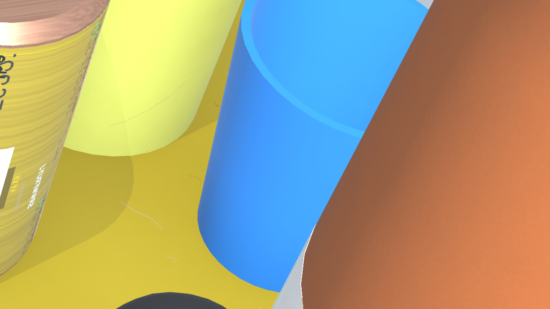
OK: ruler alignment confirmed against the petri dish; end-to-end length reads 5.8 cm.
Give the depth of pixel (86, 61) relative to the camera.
39.3 cm.
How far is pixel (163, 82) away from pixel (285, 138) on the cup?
7 cm.
